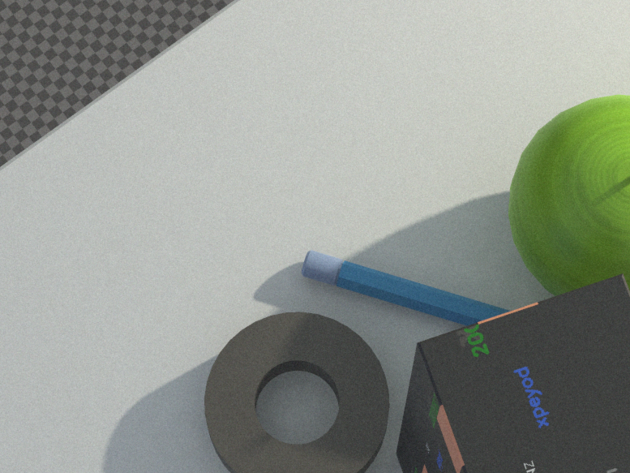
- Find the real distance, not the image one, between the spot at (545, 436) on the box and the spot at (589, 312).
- Looks like 4cm.
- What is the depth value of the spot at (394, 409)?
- Close to 86.4cm.
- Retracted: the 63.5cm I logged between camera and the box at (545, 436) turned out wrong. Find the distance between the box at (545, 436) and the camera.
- Roughly 66.2cm from the viewpoint.
